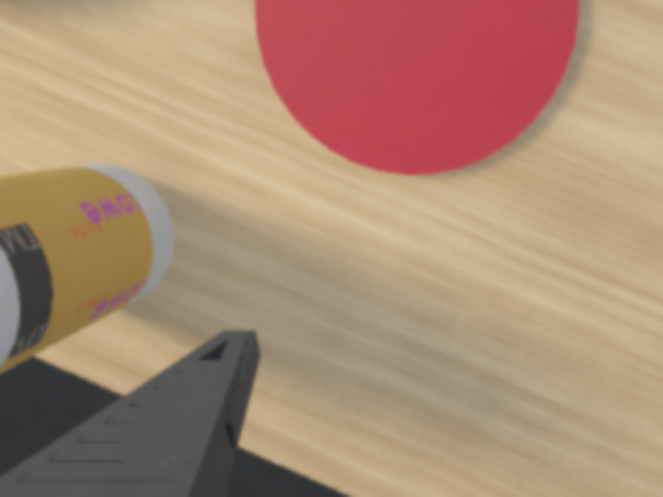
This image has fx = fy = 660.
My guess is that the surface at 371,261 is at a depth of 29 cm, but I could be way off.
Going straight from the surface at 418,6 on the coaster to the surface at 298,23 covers 4 cm.
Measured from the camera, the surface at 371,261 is 23.2 cm away.
